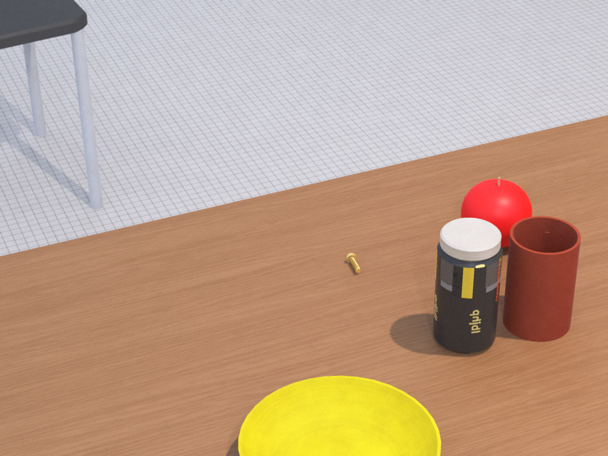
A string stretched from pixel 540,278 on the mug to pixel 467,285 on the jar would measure 0.08 metres.
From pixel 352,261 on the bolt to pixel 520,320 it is 0.22 metres.
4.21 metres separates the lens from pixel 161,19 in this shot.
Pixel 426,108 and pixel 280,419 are 2.37 metres apart.
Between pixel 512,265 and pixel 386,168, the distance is 0.4 metres.
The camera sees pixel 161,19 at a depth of 4.21 metres.
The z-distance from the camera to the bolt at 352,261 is 1.68 metres.
